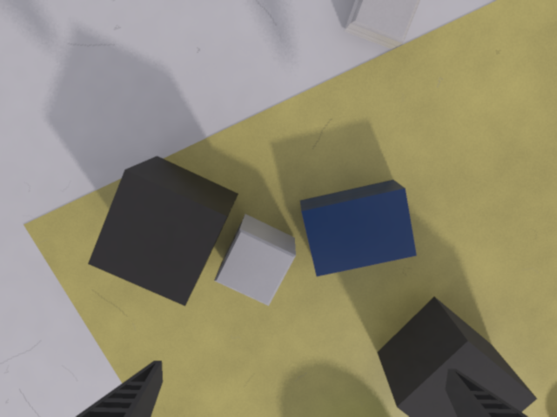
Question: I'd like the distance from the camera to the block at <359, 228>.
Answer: Roughly 7.8 in

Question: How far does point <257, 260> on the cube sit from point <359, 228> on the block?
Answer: Roughly 1.9 in

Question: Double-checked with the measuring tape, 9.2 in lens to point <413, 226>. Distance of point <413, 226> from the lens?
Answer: 9.2 in

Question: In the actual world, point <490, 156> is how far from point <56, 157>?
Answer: Roughly 8.9 in

